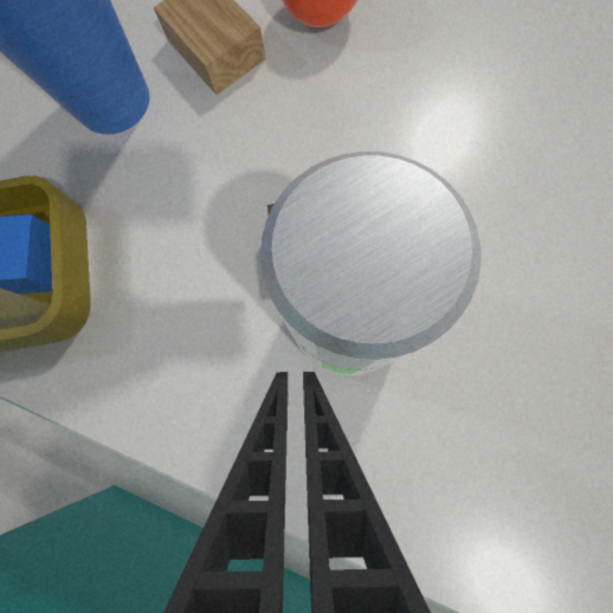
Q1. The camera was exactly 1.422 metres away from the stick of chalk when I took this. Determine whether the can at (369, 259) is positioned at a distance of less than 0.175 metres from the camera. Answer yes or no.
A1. Yes

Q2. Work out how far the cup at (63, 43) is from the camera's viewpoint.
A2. I'd estimate 0.197 metres.

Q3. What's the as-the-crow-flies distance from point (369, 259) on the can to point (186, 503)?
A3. My estimate is 0.985 metres.

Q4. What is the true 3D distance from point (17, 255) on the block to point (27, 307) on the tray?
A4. Around 0.039 metres, point to point.

